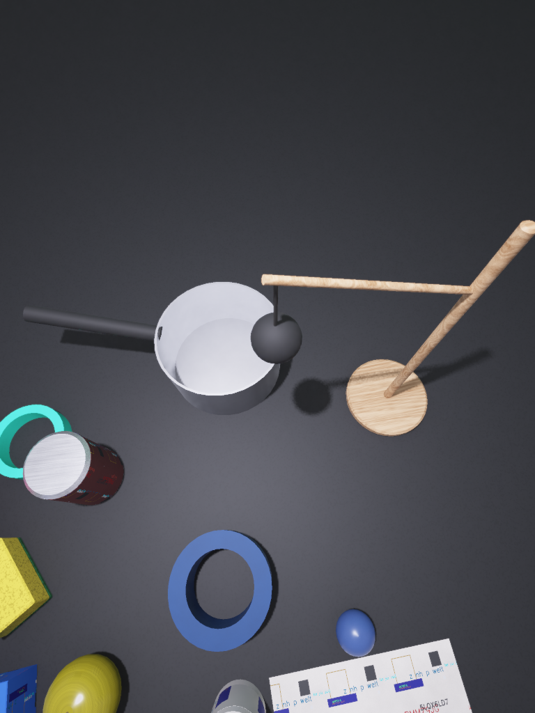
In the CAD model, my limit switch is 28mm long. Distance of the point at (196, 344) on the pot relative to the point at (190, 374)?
52mm
